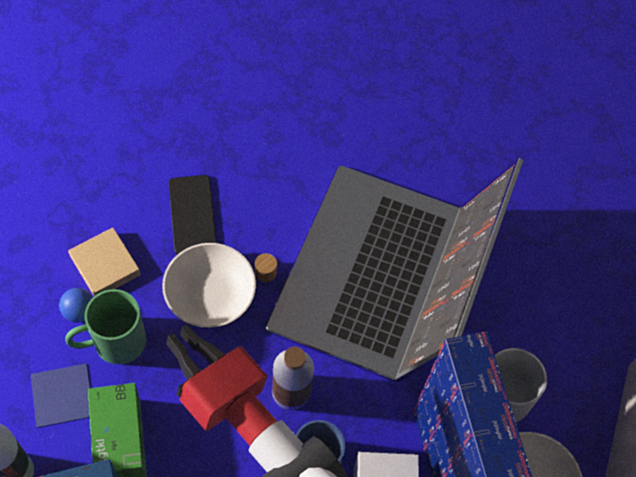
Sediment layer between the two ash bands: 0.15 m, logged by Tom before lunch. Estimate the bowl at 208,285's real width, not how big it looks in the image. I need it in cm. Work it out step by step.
Depth ≈ 160.4 cm
Edges: (168, 305), (249, 265)
Size in the image = √((249 - 168)² + (305 - 265)²) = 90 px
Focal length ≈ 1030 px
Real size = depth · size in the image / focal length = 160.4 · 90 / 1030 = 14.0 cm
